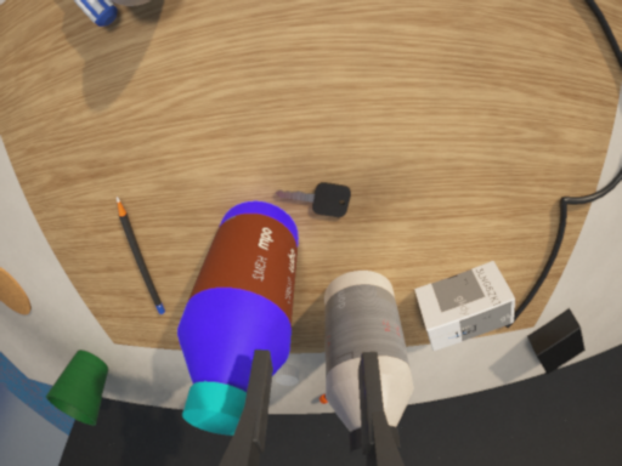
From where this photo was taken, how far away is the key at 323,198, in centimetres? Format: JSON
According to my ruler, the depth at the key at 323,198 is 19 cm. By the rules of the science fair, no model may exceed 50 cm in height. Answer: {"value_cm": 19}
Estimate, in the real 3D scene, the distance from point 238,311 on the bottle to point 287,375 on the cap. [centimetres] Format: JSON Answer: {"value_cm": 20}
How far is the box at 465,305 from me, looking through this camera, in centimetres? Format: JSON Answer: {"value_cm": 20.2}
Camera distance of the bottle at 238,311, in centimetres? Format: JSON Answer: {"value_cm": 12.4}
